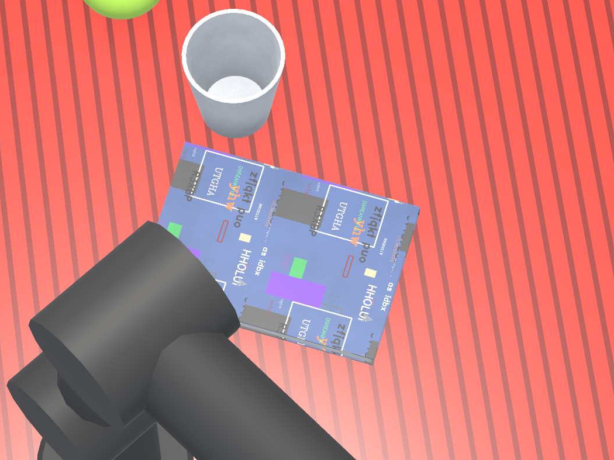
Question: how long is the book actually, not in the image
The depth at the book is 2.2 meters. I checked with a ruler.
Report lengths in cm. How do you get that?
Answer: Distance from the camera = 220.0 cm (as stated)
Edges: (159, 219), (396, 286)
Size in pixels = √((396 − 159)² + (286 − 219)²) = 246 px
Focal length ≈ 3150 px
Actual size = distance from the camera × size in pixels / focal length = 220.0 × 246 / 3150 = 17.2 cm
